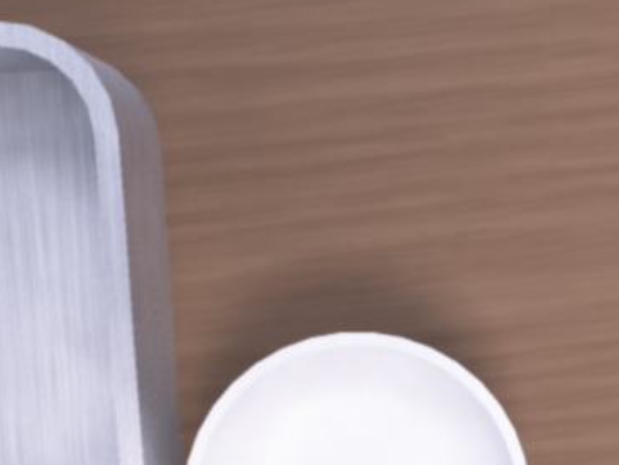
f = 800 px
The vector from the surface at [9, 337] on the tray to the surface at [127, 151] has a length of 7 cm.
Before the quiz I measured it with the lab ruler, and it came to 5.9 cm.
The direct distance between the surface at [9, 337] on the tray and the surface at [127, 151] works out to 5.9 cm.
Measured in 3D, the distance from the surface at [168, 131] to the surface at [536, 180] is 8.7 cm.
